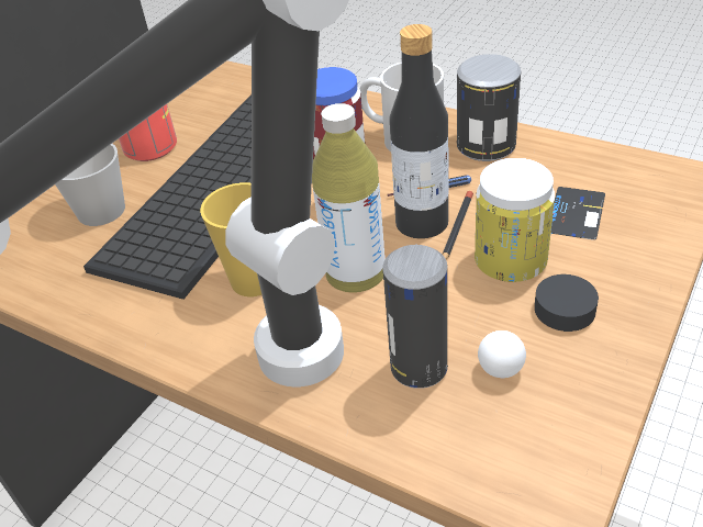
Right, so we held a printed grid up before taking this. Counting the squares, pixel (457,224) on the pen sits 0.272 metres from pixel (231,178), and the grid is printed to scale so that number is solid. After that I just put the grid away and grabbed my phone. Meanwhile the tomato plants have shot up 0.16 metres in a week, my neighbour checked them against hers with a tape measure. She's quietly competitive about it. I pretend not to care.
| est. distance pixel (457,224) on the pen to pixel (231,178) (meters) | 0.272 |
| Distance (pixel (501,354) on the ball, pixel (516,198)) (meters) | 0.142 |
